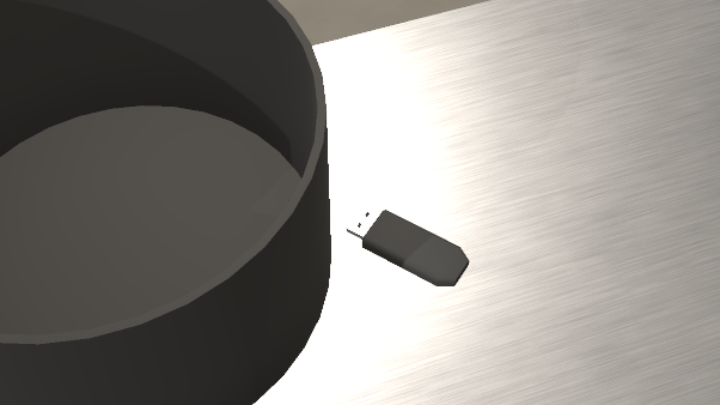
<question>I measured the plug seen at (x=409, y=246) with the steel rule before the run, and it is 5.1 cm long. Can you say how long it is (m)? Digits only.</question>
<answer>0.051</answer>
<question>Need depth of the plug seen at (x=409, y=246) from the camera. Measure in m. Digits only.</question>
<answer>0.444</answer>
